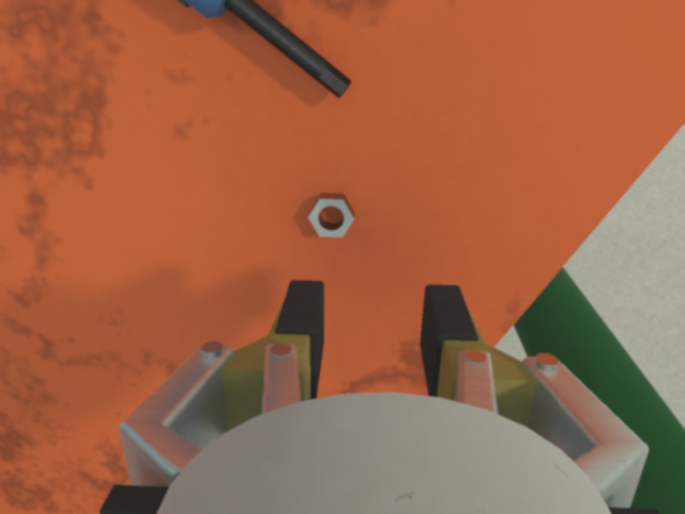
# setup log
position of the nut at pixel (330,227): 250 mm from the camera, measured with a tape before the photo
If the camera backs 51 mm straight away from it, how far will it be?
301 mm
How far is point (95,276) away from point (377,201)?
155 mm
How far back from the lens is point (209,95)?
234 mm
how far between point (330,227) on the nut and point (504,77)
102 mm
